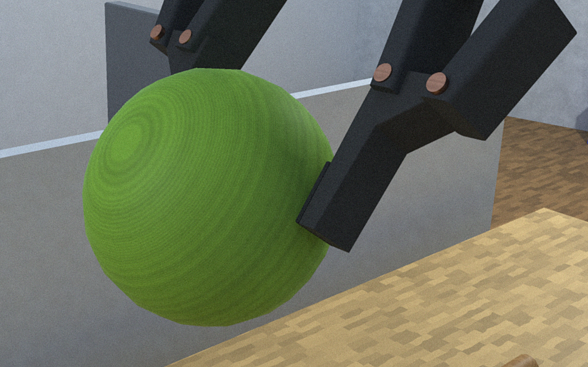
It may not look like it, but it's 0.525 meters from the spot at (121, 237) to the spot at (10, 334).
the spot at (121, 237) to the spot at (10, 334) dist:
0.525 meters
